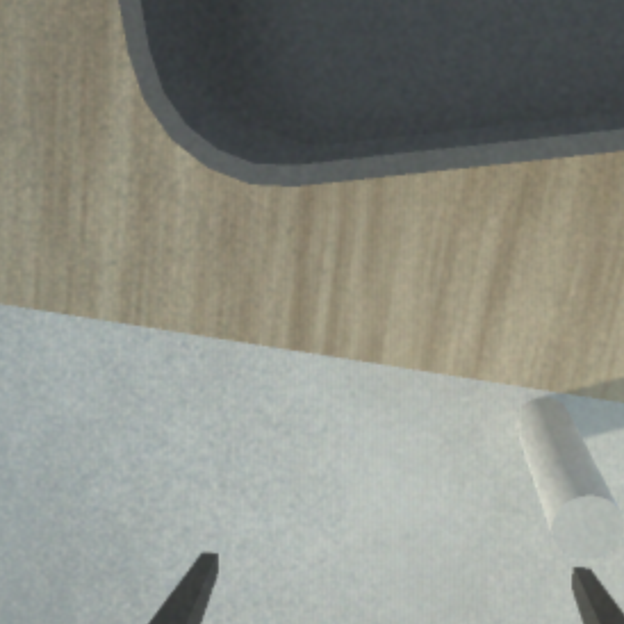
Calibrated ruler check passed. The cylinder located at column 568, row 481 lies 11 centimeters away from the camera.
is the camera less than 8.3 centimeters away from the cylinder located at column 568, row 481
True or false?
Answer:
false
